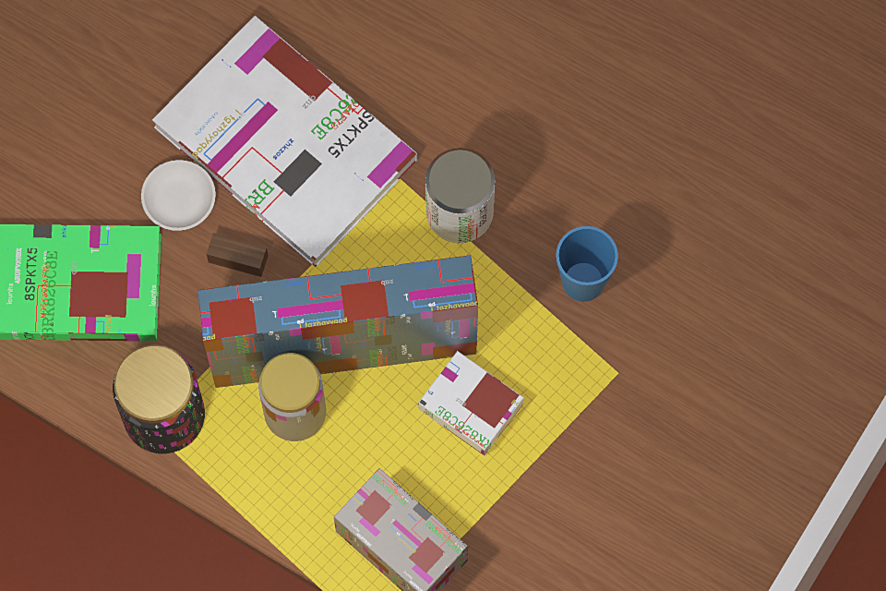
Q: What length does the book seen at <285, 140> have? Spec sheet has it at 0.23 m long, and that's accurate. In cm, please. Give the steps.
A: Real size = 23.0 cm, as given
There's nothing to calculate: the length is 23.0 cm.
